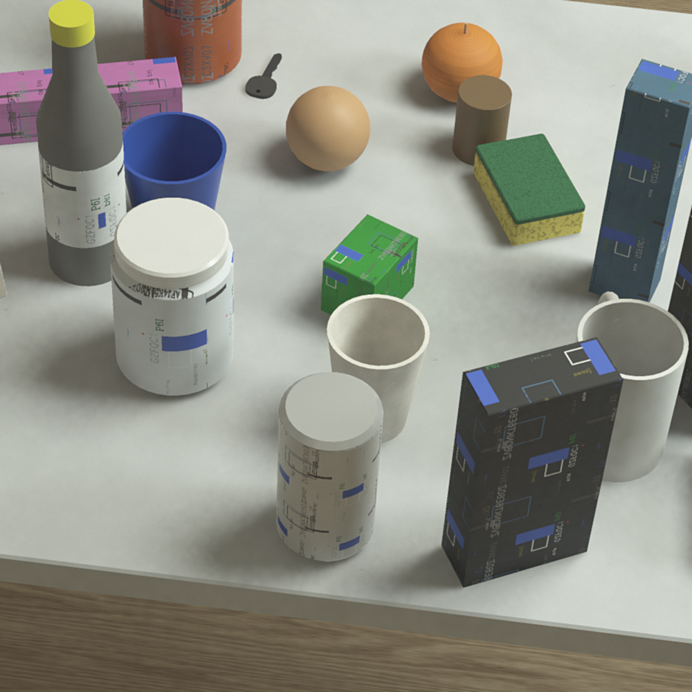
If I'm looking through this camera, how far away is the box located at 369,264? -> 1.47 meters
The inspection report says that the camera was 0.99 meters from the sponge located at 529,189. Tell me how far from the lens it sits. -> 0.99 meters
